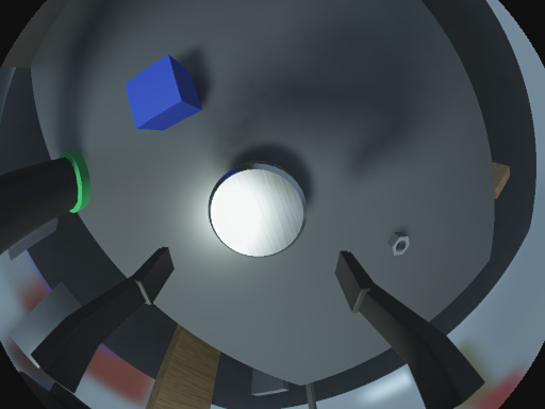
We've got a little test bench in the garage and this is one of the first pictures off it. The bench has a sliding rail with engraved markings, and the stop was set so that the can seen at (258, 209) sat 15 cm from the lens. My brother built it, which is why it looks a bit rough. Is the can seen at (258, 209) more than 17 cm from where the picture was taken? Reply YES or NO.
NO.
